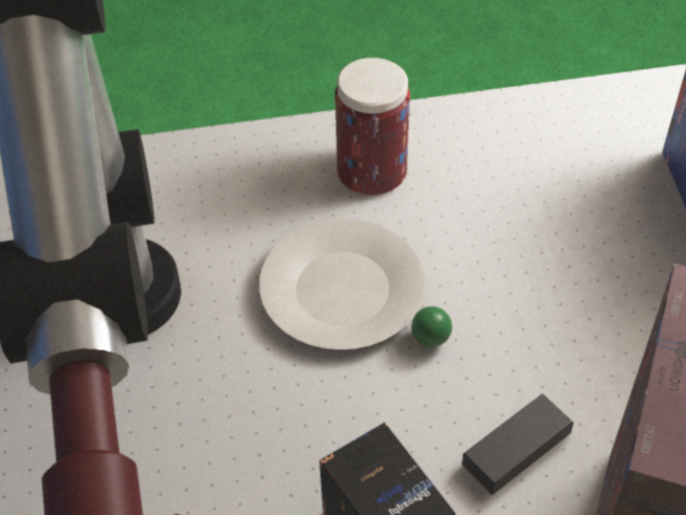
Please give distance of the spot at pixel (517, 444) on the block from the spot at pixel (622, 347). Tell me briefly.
The distance is about 179 millimetres.
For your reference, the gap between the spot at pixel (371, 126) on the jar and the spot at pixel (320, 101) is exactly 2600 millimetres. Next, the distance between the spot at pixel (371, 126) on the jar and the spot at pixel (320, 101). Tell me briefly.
I get 2600 millimetres.
